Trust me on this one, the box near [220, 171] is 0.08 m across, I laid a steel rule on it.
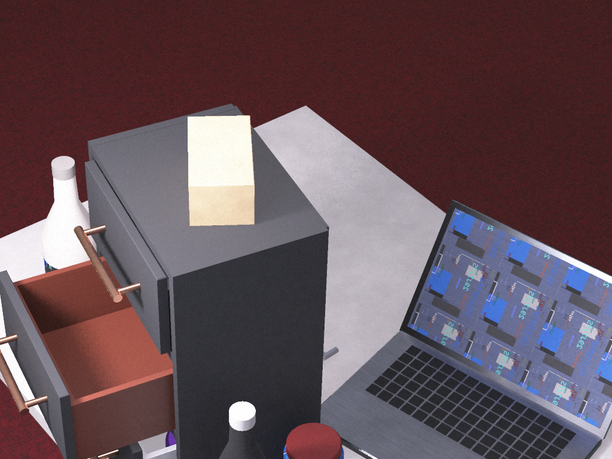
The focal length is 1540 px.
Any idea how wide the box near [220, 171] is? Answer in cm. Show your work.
Actual size = 8.0 cm (from the question)
So the width is 8.0 cm.
